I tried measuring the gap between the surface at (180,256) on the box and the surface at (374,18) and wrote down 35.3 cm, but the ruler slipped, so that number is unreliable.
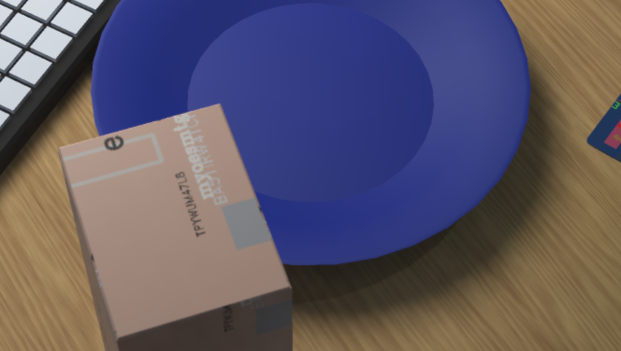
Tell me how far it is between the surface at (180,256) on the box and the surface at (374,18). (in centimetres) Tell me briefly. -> It comes to 31.8 cm.
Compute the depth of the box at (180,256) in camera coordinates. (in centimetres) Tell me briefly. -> About 55.2 cm from the camera.
